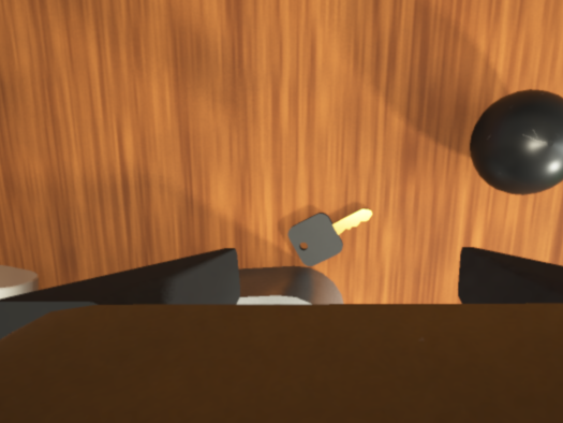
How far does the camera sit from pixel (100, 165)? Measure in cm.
18.8 cm.

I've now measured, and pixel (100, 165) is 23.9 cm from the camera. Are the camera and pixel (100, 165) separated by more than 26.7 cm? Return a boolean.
False

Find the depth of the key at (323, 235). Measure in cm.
21.2 cm.

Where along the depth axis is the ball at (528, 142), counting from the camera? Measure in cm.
13.8 cm.

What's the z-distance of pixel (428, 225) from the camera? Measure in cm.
20.1 cm.

